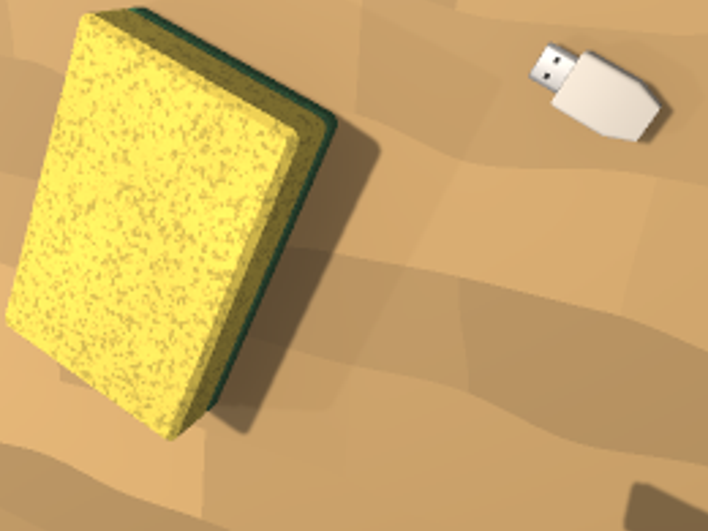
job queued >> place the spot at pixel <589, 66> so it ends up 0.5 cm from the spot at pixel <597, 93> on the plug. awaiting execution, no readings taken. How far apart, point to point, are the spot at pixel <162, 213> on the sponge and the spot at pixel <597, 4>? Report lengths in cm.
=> 10.6
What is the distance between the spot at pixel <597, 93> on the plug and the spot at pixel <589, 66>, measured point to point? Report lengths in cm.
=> 0.6
